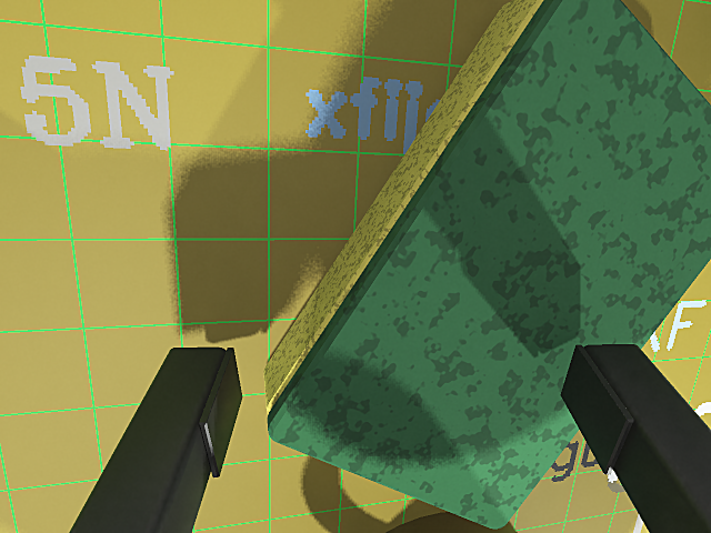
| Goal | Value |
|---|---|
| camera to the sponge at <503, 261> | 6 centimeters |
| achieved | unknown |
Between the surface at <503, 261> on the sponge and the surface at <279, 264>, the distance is 5 centimeters.
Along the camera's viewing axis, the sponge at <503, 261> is 9 centimeters out.
